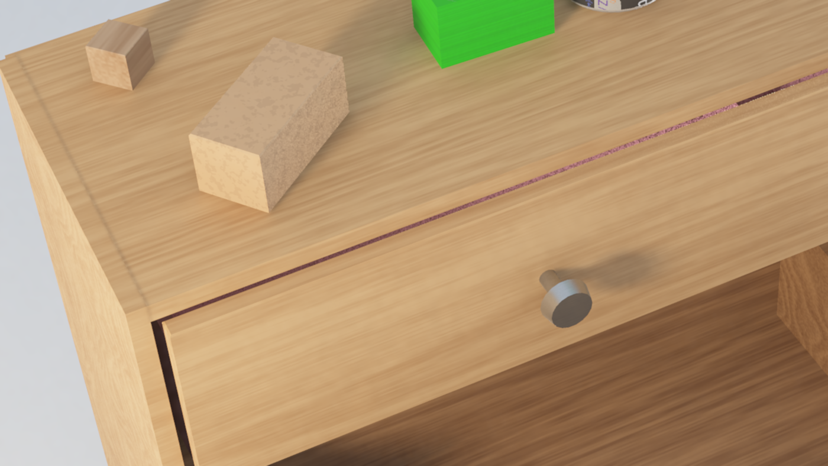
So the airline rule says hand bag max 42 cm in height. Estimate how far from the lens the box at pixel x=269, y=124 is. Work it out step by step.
True size ≈ 9.4 cm
Endpoints: (213, 194), (325, 52)
Apparent size = √((325 - 213)² + (194 - 52)²) = 181 px
Focal length ≈ 2100 px
Distance = focal length · true size / apparent size = 2100 · 9.4 / 181 = 109.1 cm
